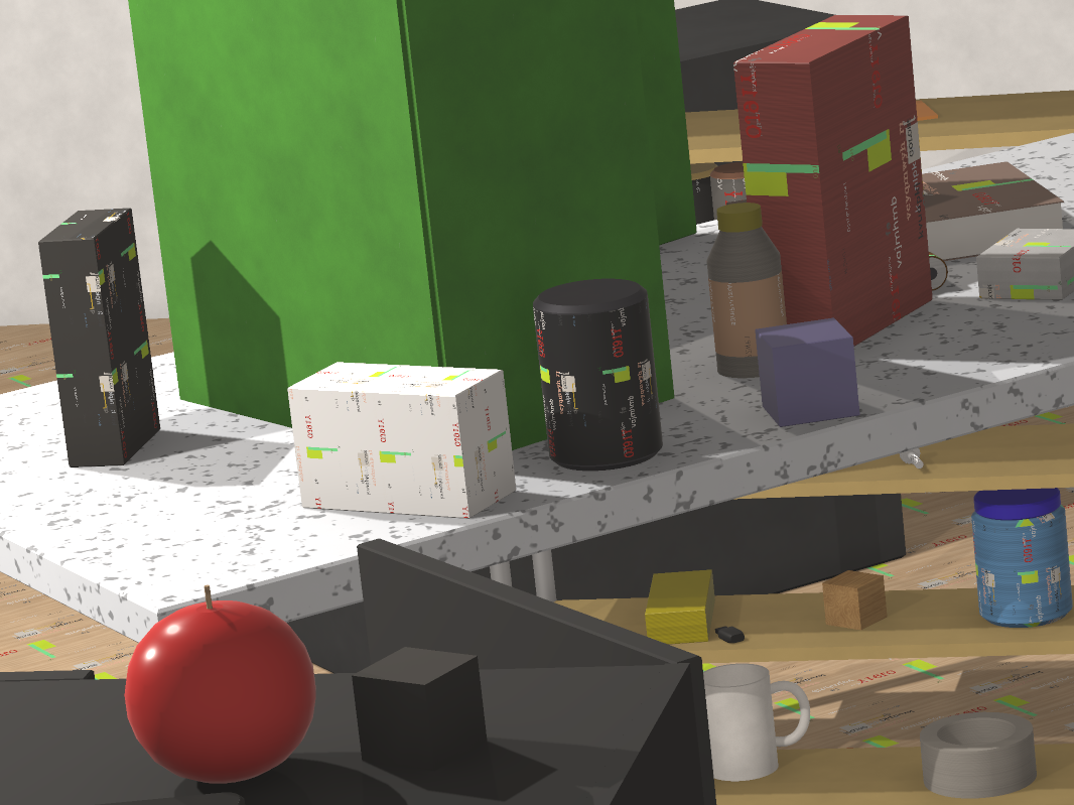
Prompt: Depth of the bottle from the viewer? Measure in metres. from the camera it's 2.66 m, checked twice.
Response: 2.66

